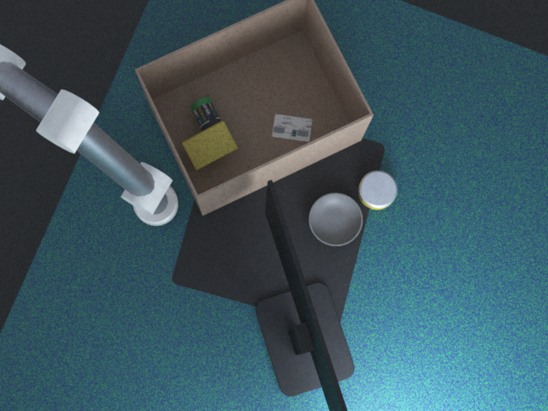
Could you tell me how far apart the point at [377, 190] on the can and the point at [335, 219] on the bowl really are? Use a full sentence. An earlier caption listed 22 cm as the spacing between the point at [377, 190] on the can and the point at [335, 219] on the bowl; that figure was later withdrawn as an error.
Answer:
From the point at [377, 190] on the can to the point at [335, 219] on the bowl it is 11 cm.
